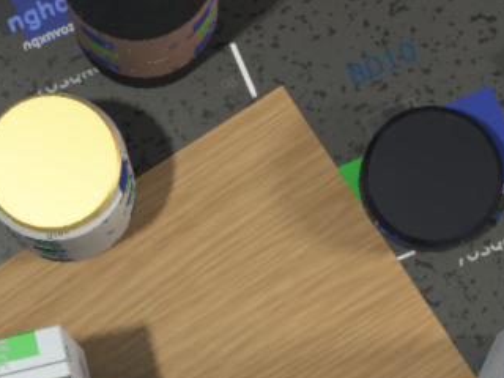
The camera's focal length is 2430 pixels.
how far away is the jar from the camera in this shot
1.32 m
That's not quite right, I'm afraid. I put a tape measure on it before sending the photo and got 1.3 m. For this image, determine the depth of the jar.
1.3 m
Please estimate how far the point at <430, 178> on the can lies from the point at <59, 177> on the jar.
0.24 m
